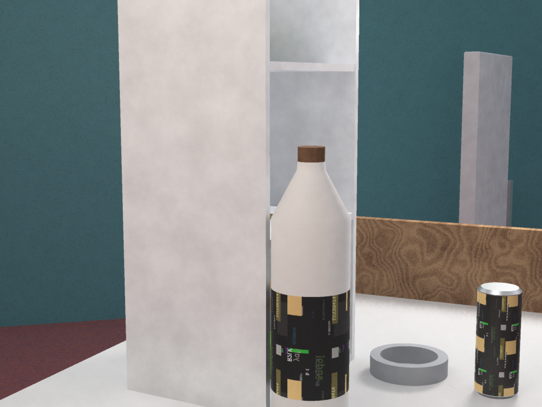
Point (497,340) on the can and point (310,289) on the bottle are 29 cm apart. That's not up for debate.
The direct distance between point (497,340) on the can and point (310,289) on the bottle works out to 29 cm.
